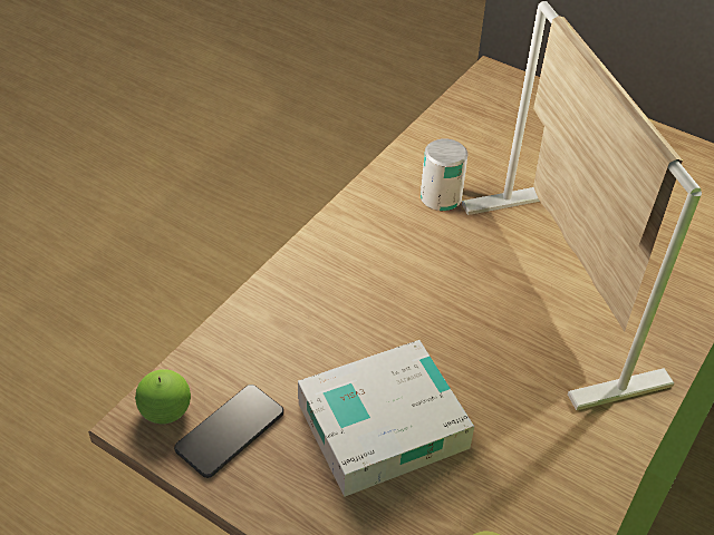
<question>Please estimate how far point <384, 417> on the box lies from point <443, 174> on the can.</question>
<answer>0.49 meters.</answer>
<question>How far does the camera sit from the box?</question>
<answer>1.31 meters.</answer>
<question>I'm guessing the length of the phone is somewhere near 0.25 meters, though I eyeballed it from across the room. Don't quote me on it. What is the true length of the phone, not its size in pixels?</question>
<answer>0.15 meters.</answer>
